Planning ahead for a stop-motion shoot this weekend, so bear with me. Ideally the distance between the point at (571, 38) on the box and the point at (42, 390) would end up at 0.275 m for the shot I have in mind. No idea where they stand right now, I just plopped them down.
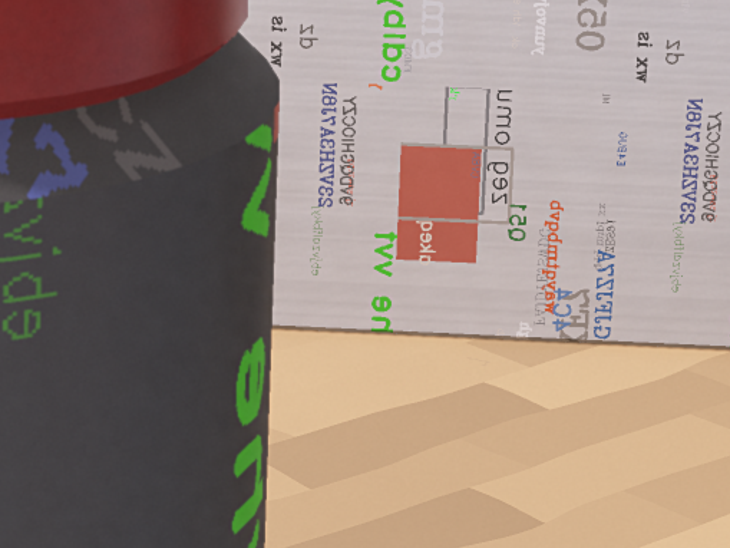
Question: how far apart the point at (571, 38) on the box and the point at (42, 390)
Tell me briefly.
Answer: Just about 0.314 m.

